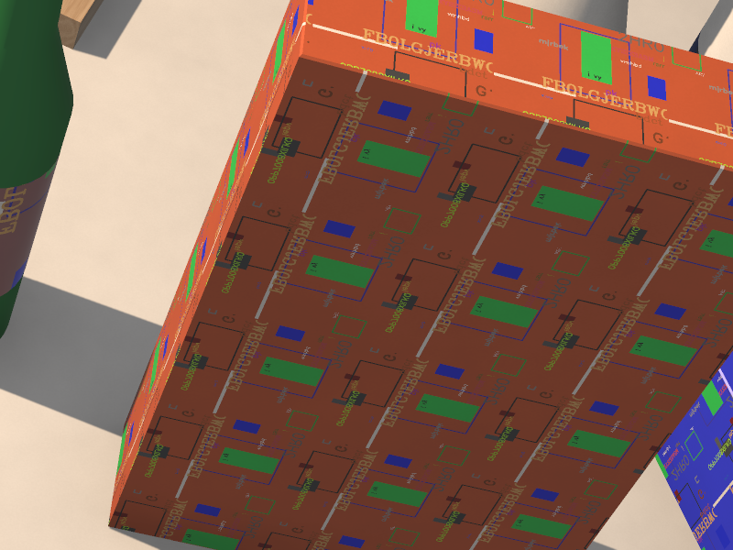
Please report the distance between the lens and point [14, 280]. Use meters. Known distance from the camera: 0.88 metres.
0.88 metres
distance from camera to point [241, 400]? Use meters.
about 0.804 metres
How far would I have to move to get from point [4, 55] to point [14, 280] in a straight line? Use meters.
about 0.131 metres
